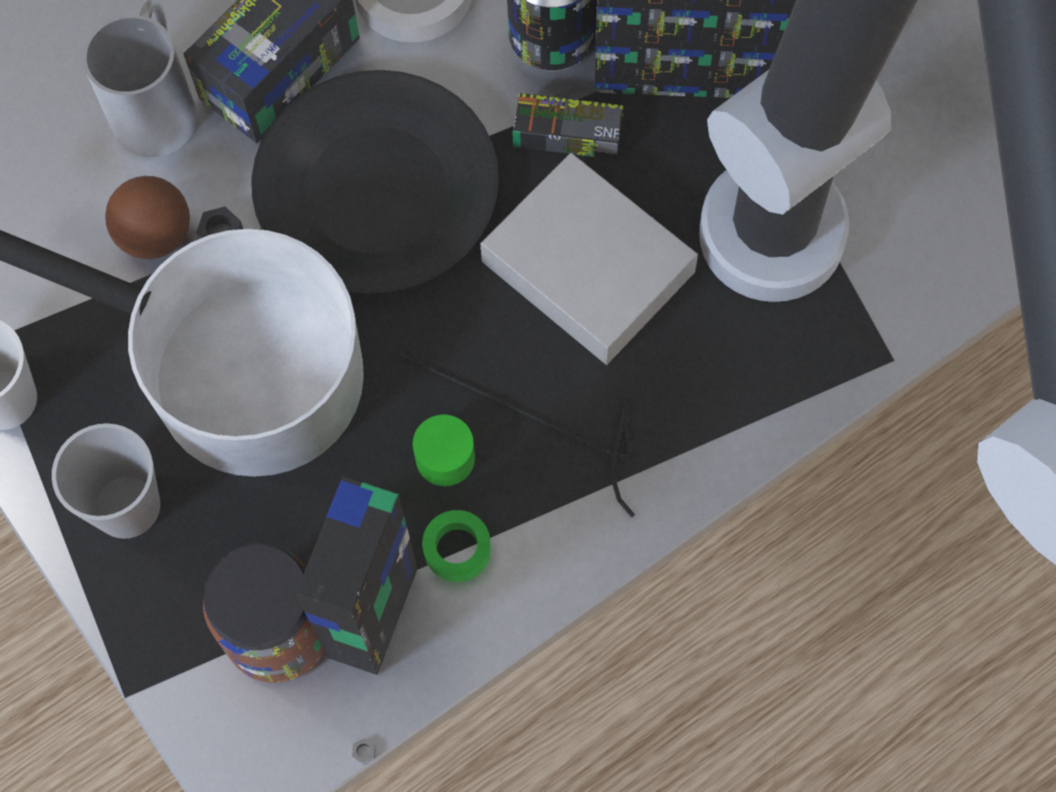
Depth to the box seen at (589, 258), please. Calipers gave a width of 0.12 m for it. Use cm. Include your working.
Actual span ≈ 12.0 cm (as stated)
Edges: (522, 201), (656, 313)
Apparent span = √((656 − 522)² + (313 − 201)²) = 175 px
Focal length ≈ 1970 px
Distance = focal length × actual span / apparent span = 1970 × 12.0 / 175 = 135.1 cm
